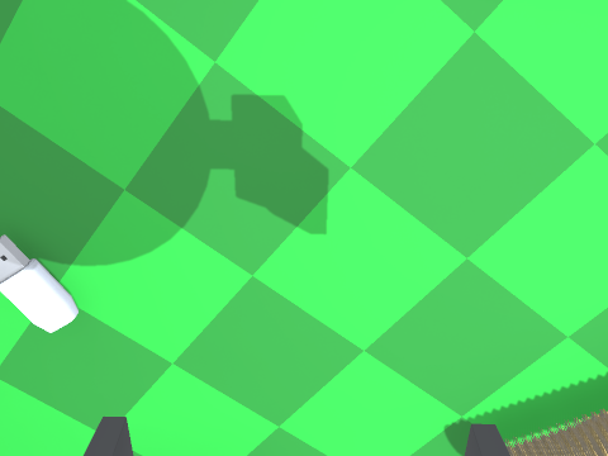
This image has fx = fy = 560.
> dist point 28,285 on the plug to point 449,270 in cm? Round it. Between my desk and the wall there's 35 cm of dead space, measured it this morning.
It comes to 14 cm.
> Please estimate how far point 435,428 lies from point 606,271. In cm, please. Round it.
9 cm or so.
